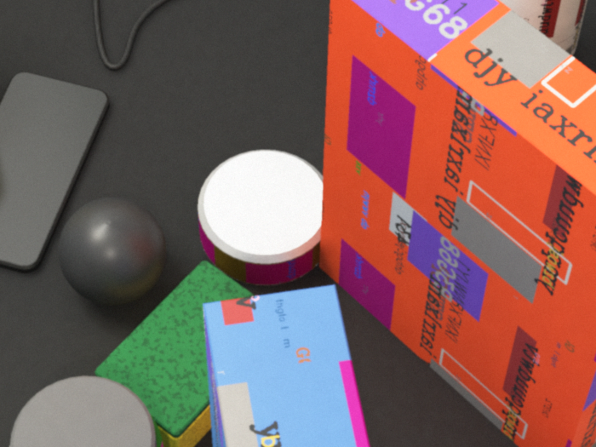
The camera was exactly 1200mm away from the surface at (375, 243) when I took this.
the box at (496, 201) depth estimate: 1034mm
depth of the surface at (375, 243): 1200mm
